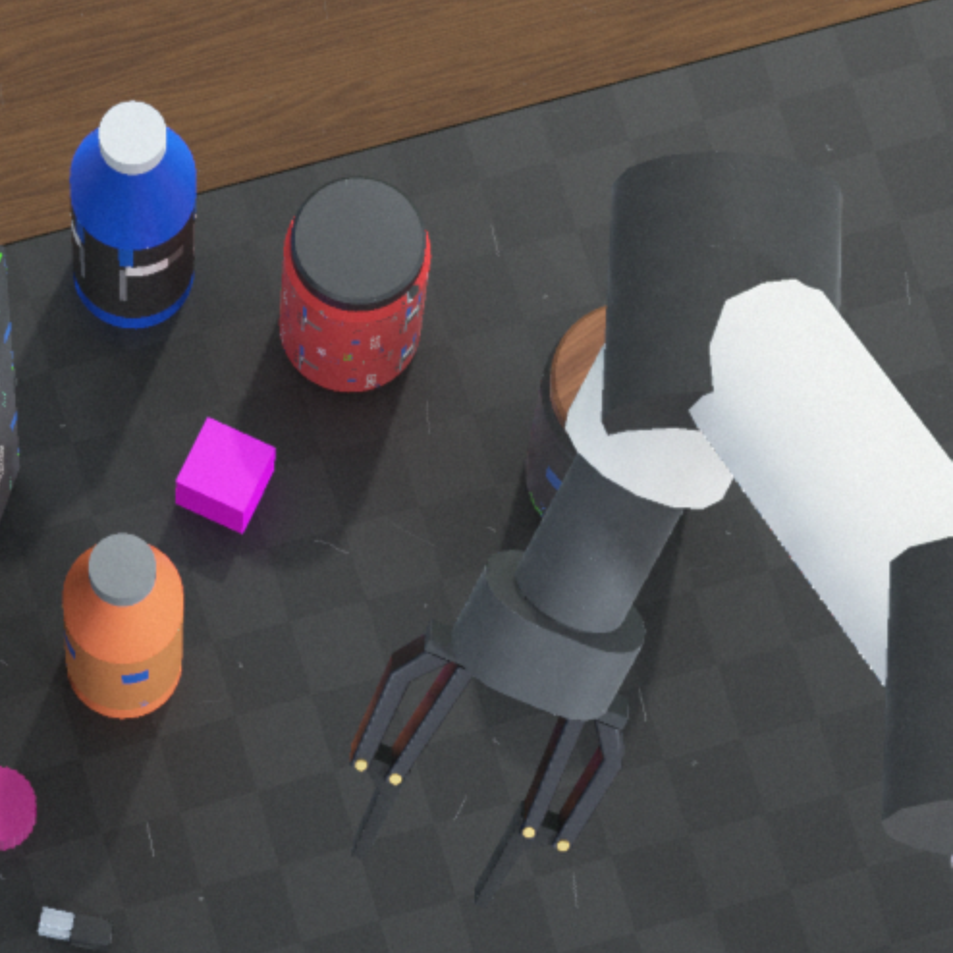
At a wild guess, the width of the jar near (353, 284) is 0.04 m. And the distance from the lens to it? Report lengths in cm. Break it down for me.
True size ~ 6.6 cm
Edges: (281, 277), (425, 289)
Apparent size = sqrt((425 - 281)**2 + (289 - 277)**2) = 144 px
Focal length ~ 5930 px
Depth = focal length * true size / apparent size = 5930 * 6.6 / 144 = 271.8 cm
